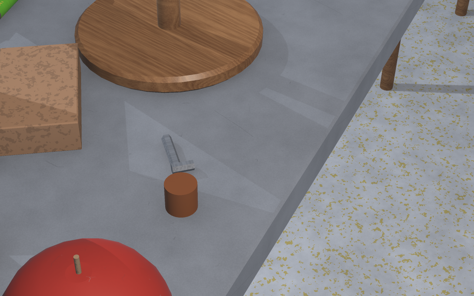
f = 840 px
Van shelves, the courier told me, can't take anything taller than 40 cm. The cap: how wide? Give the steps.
Depth: about 49.7 cm
Endpoints: (164, 195), (197, 194)
Apparent size = sqrt((197 - 164)^2 + (195 - 194)^2) = 33 px
True size = depth * apparent size / focal length = 49.7 * 33 / 840 = 2.0 cm
